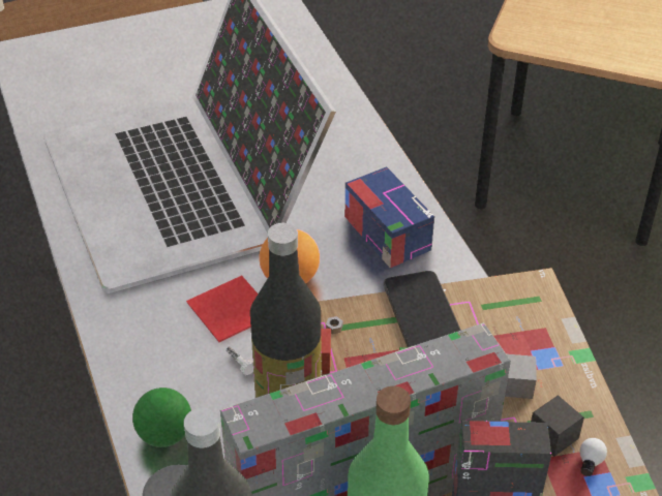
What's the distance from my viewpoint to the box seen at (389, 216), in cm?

The box seen at (389, 216) sits 154 cm from the camera.

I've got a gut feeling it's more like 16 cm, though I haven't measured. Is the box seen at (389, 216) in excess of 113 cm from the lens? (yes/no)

yes

